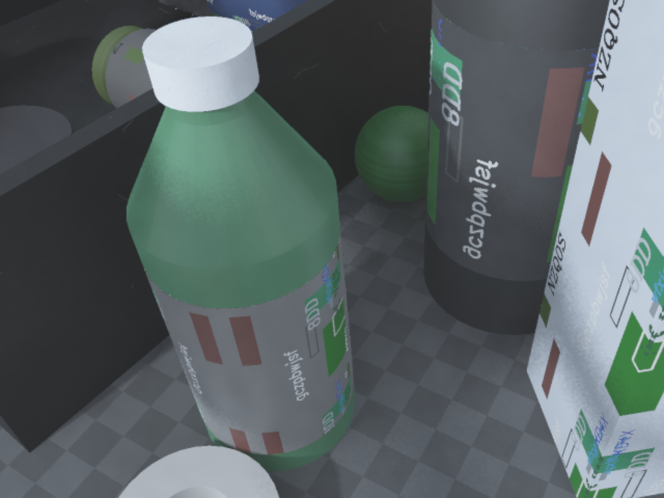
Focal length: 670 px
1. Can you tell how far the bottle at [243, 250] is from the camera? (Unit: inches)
Approximately 7.9 in
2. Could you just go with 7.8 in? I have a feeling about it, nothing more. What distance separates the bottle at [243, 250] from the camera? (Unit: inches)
Approximately 7.9 in
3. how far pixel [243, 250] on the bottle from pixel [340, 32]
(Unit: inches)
Approximately 7.7 in
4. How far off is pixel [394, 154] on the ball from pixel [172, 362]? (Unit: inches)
Approximately 6.3 in
